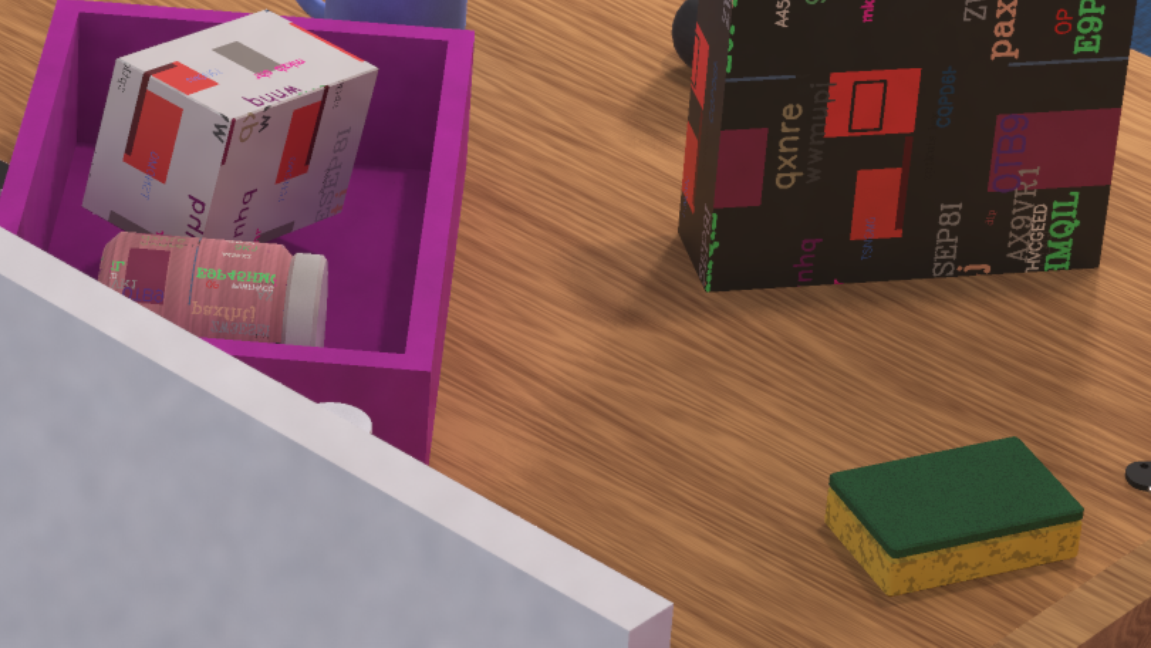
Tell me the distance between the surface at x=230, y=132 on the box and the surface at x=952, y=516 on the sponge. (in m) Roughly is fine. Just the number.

0.4

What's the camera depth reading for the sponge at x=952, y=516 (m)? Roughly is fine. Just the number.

2

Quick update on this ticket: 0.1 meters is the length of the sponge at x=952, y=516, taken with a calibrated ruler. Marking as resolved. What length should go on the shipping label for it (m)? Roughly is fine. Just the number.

0.1

